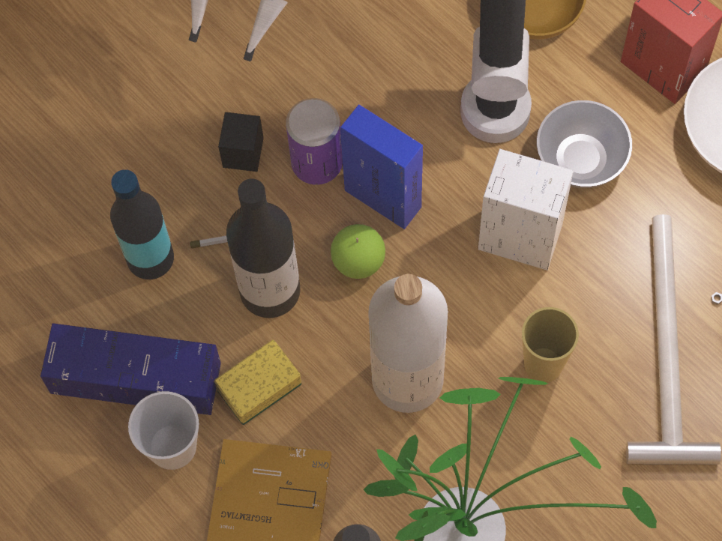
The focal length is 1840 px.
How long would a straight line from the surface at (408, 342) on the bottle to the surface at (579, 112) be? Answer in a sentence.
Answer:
They're about 0.49 m apart.
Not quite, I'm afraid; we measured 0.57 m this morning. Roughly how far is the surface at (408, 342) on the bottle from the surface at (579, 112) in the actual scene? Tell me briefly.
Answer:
0.57 m, as you mentioned.
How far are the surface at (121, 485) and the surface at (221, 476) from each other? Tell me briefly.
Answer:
Straight line: 0.14 m.
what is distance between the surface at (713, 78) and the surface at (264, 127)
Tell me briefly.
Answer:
Straight line: 0.67 m.
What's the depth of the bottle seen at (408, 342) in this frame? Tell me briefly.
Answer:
2.33 m.
